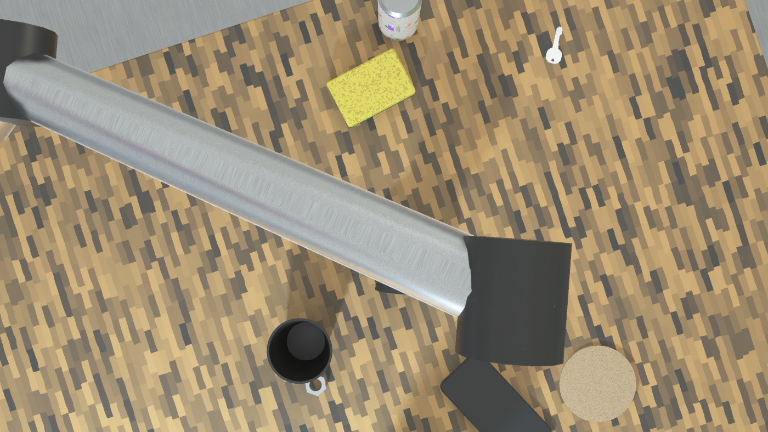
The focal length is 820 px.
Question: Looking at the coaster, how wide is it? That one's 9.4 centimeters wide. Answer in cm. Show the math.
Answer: Real span = 9.4 cm (from the question)
So the width is 9.4 cm.
